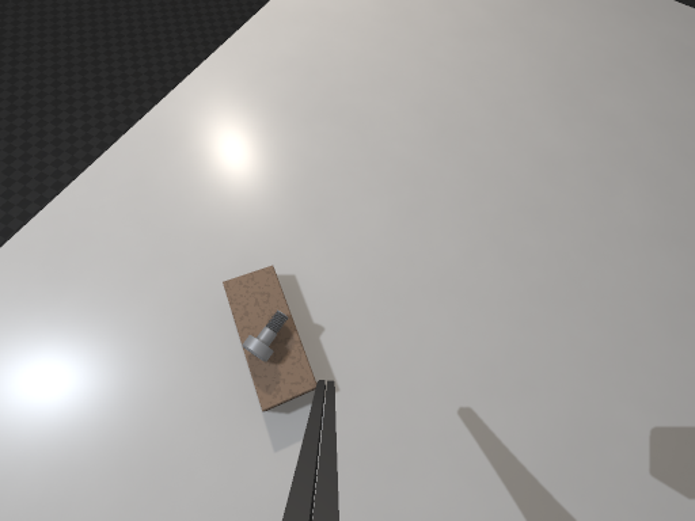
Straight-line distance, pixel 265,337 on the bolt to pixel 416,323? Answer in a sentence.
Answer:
In the real scene, pixel 265,337 on the bolt and pixel 416,323 are separated by 0.117 m, point to point.
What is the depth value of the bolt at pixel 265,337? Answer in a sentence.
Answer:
Measured from the camera, the bolt at pixel 265,337 is 0.22 m away.
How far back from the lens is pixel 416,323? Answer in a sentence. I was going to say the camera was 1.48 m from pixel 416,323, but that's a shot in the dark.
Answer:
Relative to the camera, pixel 416,323 sits at a depth of 0.27 m.
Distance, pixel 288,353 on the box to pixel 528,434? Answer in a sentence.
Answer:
The vector from pixel 288,353 on the box to pixel 528,434 has a length of 0.181 m.
